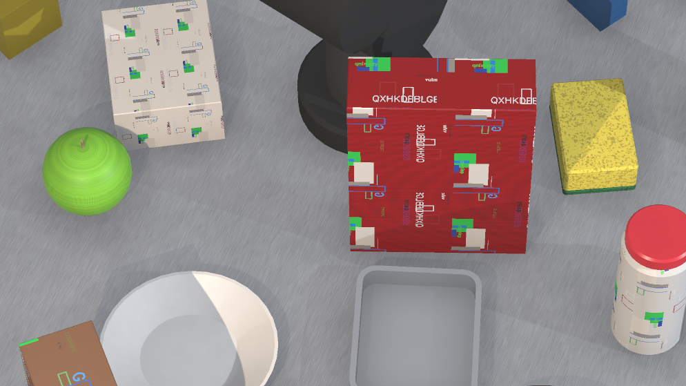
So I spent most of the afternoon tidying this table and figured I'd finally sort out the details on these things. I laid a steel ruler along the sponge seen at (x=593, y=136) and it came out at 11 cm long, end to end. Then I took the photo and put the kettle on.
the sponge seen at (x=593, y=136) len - 11 cm.
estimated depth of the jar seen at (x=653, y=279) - 218 cm.
